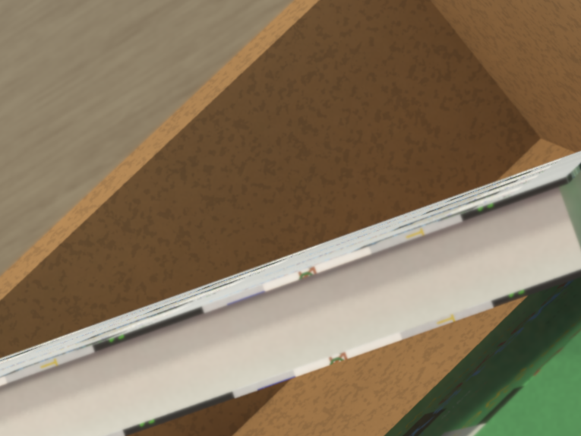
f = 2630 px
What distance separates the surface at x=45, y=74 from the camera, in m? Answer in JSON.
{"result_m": 3.949}
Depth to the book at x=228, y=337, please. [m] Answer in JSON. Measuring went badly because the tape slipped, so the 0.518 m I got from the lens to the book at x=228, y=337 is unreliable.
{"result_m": 0.363}
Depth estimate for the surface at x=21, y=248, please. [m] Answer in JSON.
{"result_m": 3.462}
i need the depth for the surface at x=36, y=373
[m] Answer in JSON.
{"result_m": 0.367}
